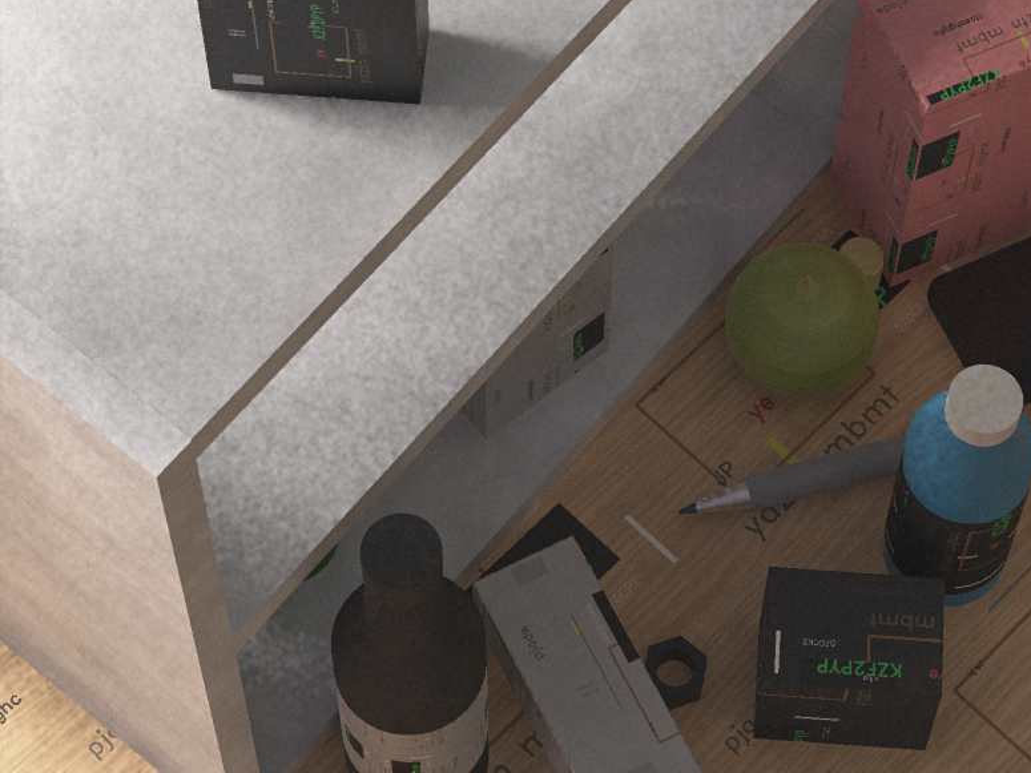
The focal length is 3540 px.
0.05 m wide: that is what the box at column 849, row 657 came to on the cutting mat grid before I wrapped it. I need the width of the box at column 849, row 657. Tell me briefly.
From what you told me, 0.05 m.
